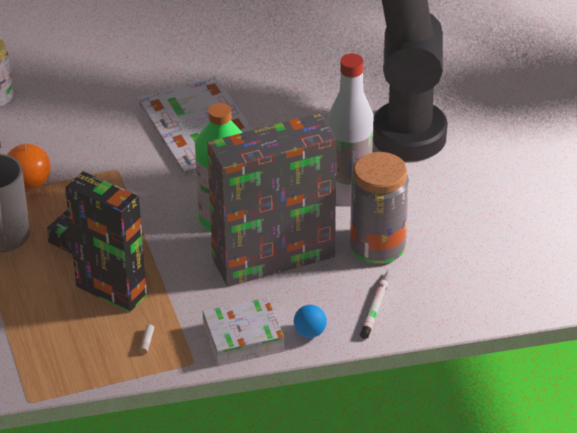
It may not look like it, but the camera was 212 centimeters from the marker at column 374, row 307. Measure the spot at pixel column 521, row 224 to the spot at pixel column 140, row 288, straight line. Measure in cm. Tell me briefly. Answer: 44 centimeters
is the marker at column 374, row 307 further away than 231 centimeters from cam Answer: No.
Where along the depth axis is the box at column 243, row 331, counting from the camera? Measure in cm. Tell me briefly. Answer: Depth: 208 centimeters.
